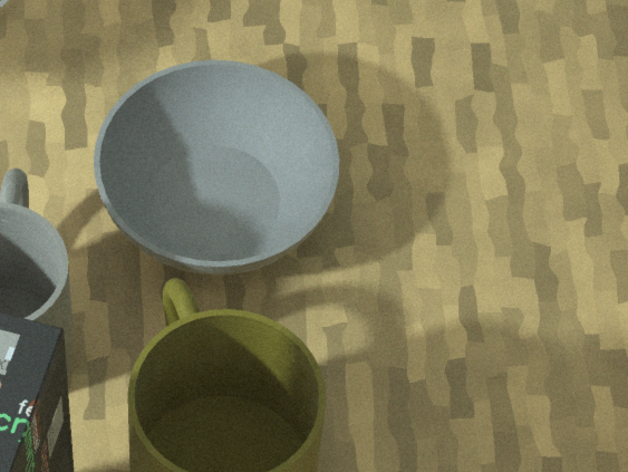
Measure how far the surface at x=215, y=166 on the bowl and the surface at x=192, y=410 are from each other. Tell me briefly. Estimated: 14 centimetres.
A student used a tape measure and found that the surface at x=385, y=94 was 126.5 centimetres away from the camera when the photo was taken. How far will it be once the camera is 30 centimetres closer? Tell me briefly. That comes to 96.5 centimetres.
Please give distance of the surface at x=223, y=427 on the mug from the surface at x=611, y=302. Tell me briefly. 20.7 centimetres
